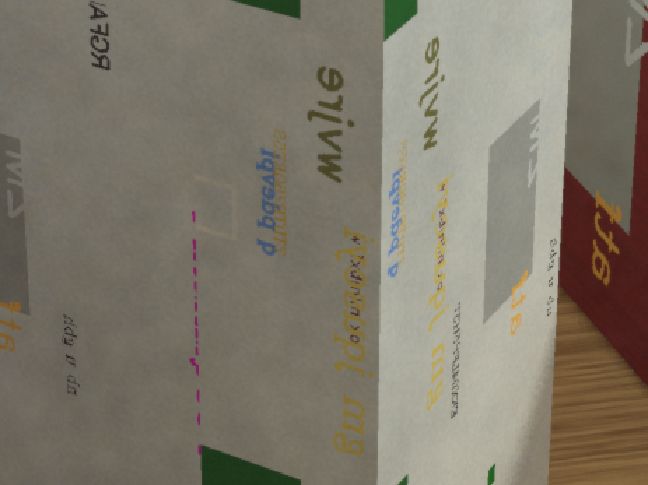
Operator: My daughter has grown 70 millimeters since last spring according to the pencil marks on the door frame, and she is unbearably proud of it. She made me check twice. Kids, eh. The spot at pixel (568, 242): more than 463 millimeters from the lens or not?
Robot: yes
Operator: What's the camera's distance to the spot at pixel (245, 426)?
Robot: ~431 millimeters
